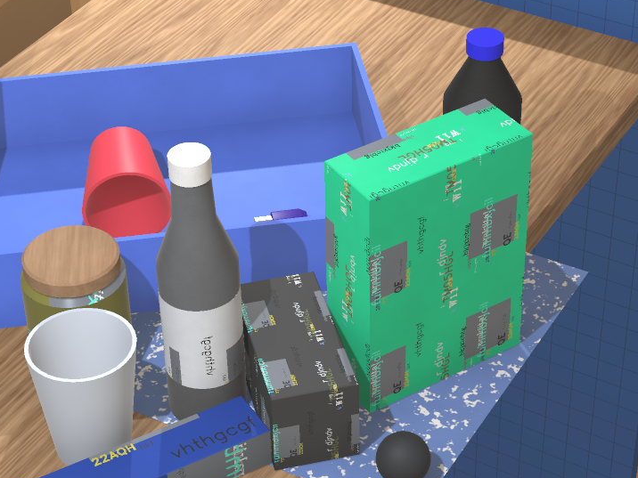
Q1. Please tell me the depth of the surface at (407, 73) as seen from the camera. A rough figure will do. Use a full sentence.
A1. The distance between the lens and the surface at (407, 73) is 1.7 m.

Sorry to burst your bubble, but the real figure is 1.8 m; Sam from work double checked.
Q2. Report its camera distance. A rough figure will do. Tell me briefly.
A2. The surface at (407, 73) is at a depth of 1.8 m.

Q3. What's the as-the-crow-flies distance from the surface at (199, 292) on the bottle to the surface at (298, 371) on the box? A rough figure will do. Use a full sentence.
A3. The segment joining the surface at (199, 292) on the bottle and the surface at (298, 371) on the box has a length of 0.1 m.

